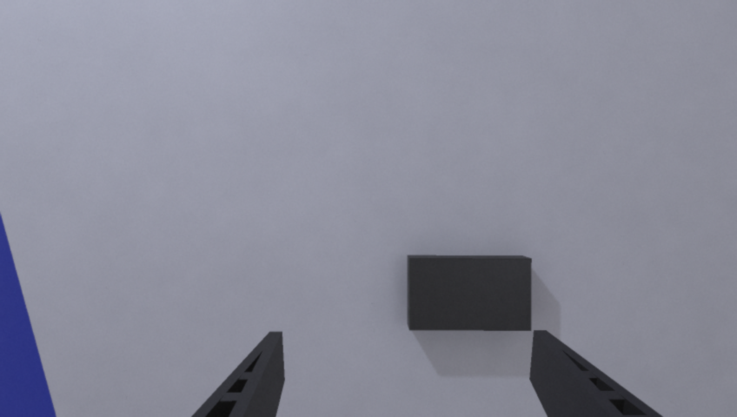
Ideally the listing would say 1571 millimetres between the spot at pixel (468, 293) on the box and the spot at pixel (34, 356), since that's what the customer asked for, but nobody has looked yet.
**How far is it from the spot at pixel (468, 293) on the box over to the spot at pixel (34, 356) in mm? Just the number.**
1384

